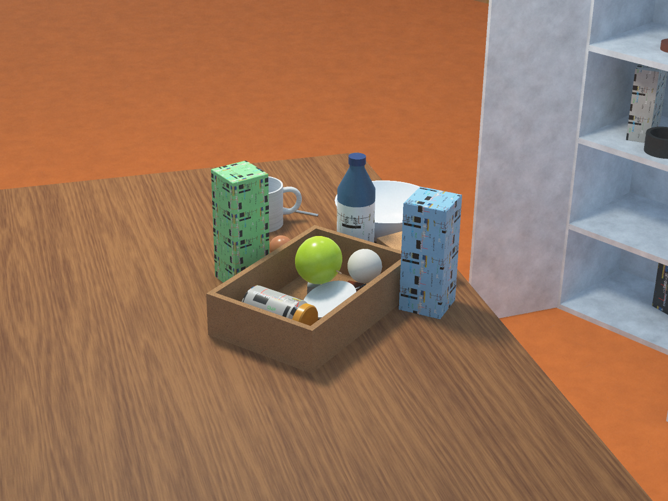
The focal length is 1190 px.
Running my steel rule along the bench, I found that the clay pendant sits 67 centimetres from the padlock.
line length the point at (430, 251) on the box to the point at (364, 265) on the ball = 11 centimetres
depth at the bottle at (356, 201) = 204 centimetres
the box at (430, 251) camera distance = 190 centimetres
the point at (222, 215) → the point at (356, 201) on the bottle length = 23 centimetres
